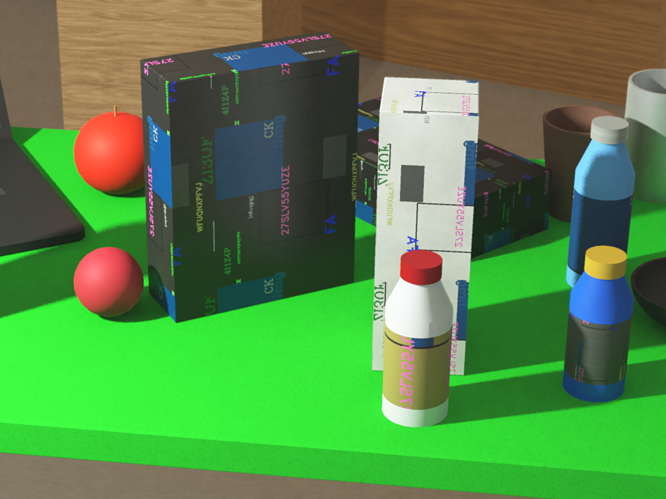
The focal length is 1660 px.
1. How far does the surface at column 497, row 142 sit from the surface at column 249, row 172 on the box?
2.62 meters
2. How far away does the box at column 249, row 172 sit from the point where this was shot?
1.32 meters
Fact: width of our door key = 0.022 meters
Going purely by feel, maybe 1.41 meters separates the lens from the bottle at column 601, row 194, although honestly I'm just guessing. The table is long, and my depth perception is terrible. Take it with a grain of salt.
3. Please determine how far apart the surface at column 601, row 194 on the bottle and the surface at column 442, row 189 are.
0.21 meters
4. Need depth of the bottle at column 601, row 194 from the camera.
1.37 meters
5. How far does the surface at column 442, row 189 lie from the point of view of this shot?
1.21 meters
